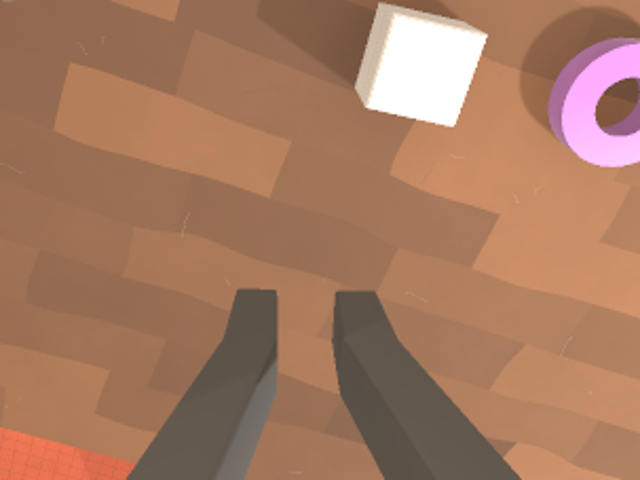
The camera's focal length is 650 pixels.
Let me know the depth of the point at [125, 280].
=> 40.8 cm
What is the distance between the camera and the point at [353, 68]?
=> 35.9 cm
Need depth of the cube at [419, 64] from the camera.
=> 31.5 cm
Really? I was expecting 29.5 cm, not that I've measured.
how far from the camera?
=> 31.5 cm
